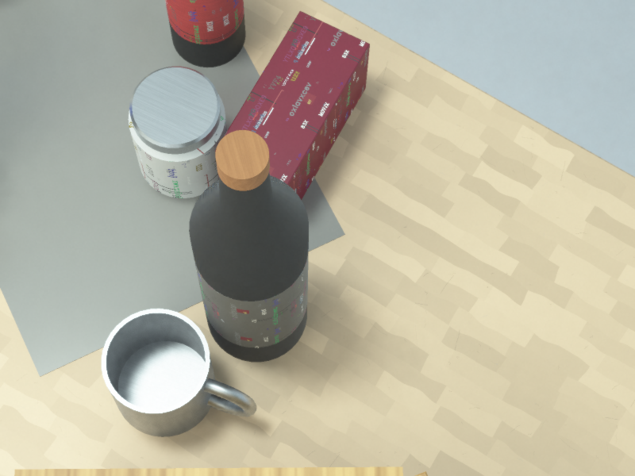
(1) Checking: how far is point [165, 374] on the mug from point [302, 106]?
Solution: ~8.8 inches
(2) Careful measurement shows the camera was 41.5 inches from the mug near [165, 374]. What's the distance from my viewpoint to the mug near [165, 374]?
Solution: 41.5 inches
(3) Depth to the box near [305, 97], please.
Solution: ~41.4 inches
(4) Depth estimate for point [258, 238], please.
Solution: ~33.8 inches
